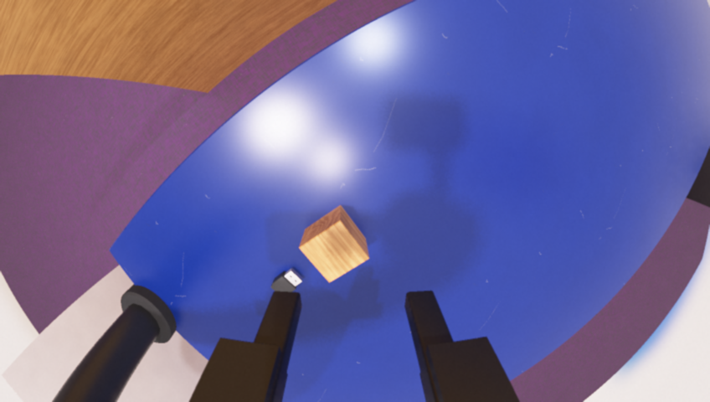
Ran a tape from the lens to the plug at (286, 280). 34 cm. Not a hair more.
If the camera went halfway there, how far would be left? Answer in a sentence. It works out to 17 cm.
